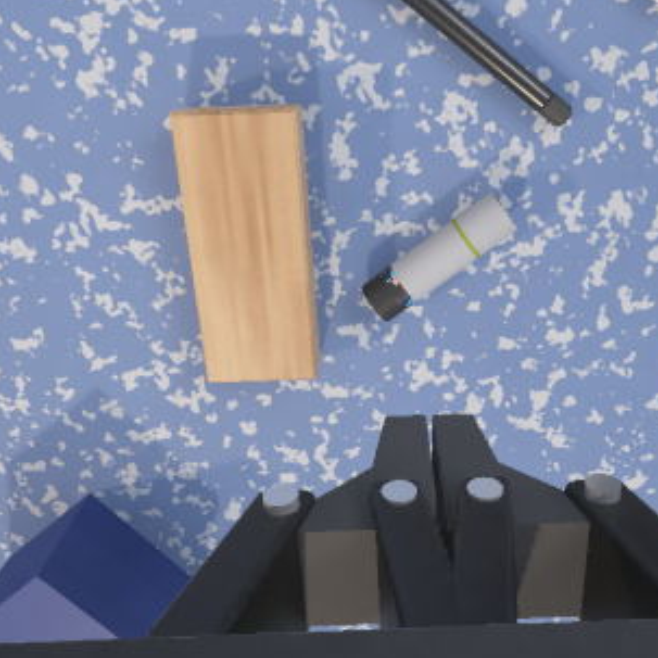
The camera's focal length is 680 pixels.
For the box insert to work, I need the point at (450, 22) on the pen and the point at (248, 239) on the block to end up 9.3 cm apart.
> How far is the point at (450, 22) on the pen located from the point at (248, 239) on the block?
about 8.3 cm
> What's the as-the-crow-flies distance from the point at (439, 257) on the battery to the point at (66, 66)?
about 12.1 cm
